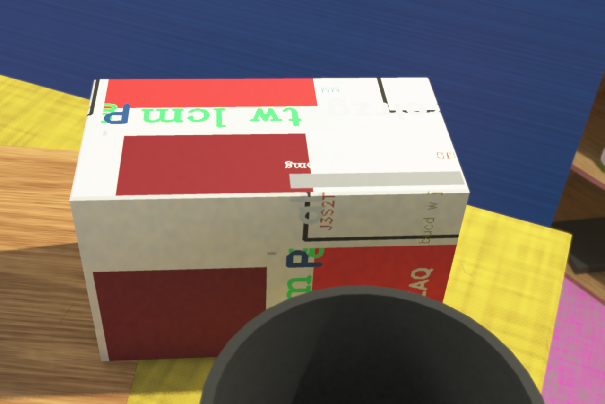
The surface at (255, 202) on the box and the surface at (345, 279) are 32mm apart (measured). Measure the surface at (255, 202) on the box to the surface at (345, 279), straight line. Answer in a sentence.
A straight line from the surface at (255, 202) on the box to the surface at (345, 279) would be 32mm long.
